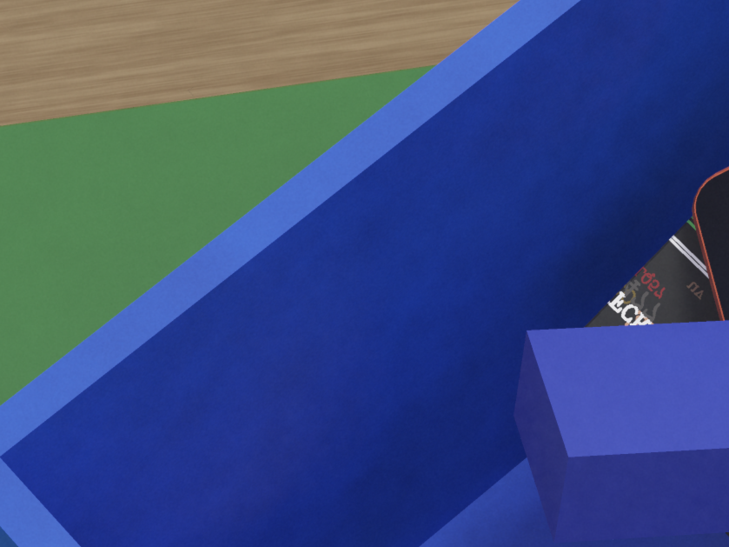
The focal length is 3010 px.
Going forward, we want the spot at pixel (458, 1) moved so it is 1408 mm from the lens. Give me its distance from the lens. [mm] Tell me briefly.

Relative to the camera, the spot at pixel (458, 1) sits at a depth of 1580 mm.

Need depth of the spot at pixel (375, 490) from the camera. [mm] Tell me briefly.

The depth of the spot at pixel (375, 490) is 898 mm.

